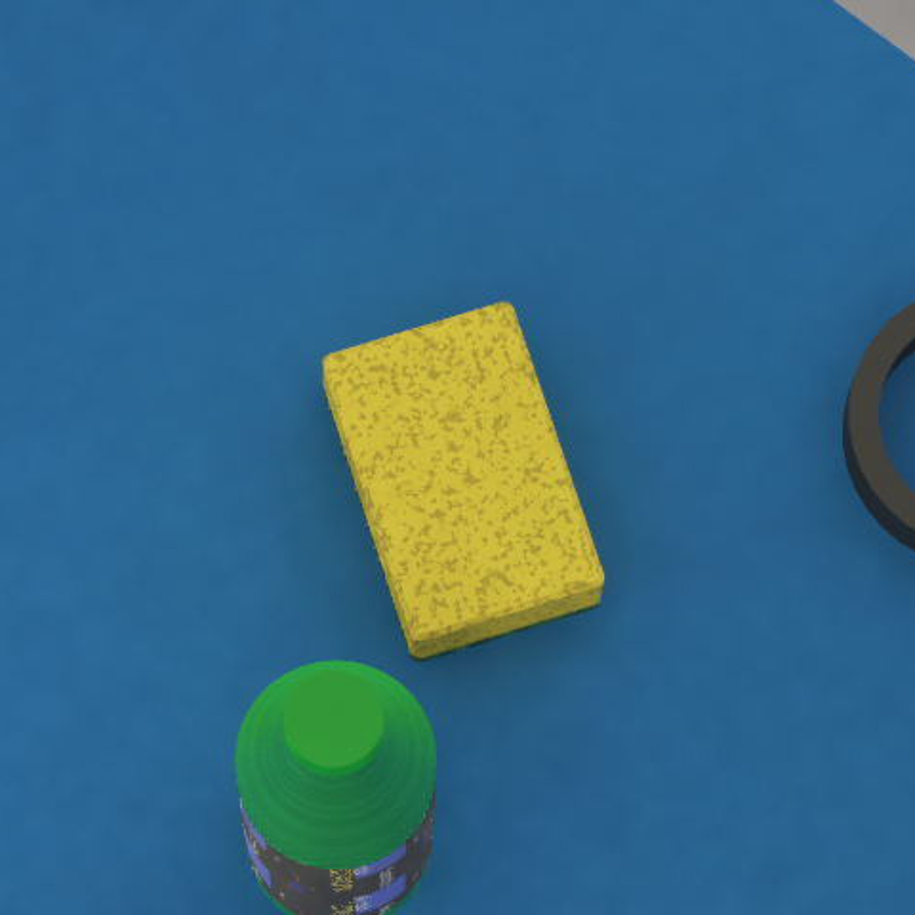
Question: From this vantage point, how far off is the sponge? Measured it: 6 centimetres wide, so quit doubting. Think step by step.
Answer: Physical span: about 6.0 cm (from the question)
Endpoints: (365, 513), (559, 449)
Apparent span = sqrt((559 - 365)^2 + (513 - 449)^2) = 204 px
Focal length: about 4570 px
Depth = focal length * physical span / apparent span = 4570 * 6.0 / 204 = 134.4 cm
